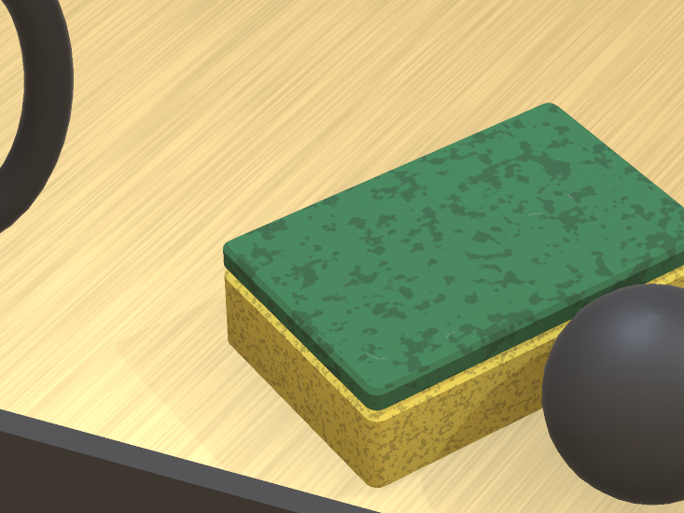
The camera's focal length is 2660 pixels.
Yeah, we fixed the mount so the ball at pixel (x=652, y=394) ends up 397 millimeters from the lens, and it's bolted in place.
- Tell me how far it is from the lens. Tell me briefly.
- Using the given value, 397 millimeters.
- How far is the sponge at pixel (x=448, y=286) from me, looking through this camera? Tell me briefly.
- 426 millimeters.
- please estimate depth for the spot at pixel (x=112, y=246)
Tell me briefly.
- Depth: 470 millimeters.
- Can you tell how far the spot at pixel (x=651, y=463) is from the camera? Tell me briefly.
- It's 400 millimeters away.
